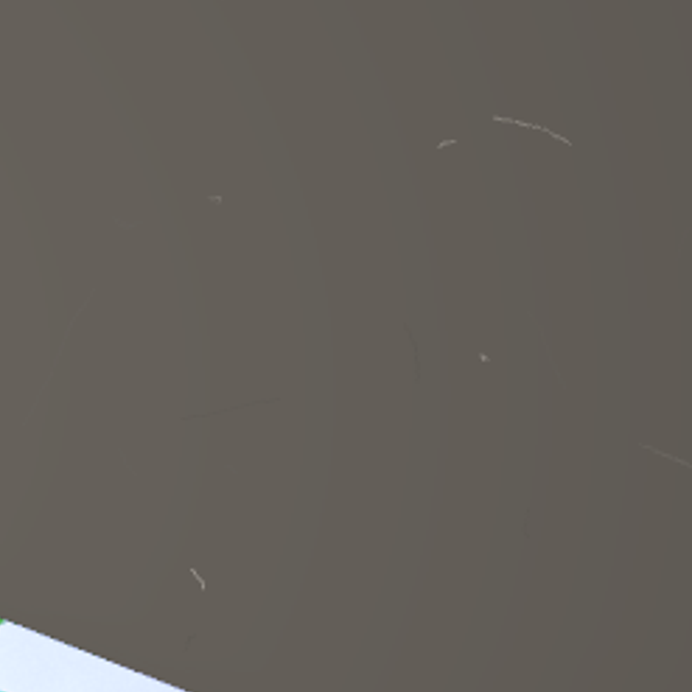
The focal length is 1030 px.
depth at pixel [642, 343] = 213 millimeters
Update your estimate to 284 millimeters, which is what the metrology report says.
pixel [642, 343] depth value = 284 millimeters
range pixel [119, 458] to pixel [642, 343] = 138 millimeters
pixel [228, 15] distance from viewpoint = 267 millimeters
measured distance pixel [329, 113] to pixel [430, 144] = 27 millimeters
